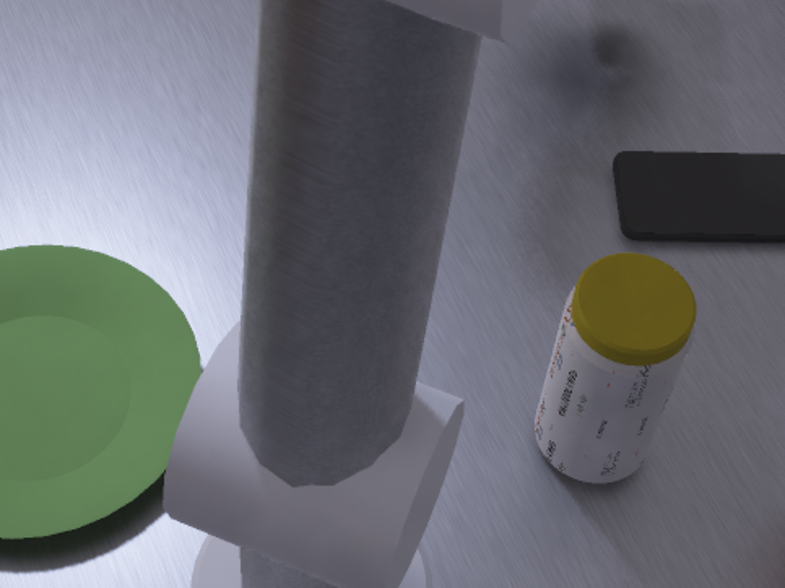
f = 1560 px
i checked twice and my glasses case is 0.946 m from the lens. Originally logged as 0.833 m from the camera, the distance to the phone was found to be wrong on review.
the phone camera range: 1.052 m.
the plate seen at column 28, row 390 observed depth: 0.942 m.
